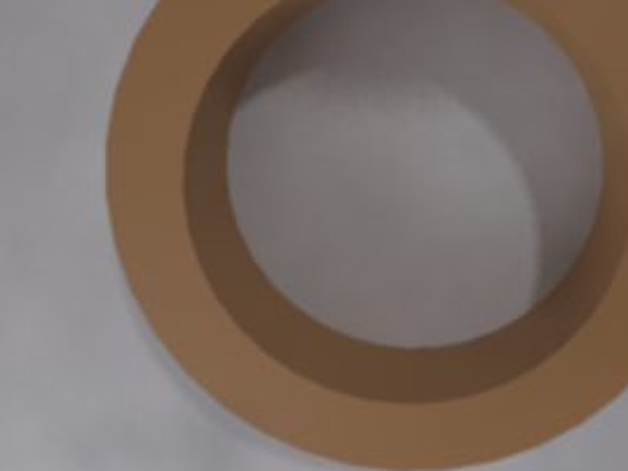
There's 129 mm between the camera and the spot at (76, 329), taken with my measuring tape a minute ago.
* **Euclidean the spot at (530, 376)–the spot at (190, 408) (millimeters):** 70
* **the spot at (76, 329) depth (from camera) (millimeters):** 129
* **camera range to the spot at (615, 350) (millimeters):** 88
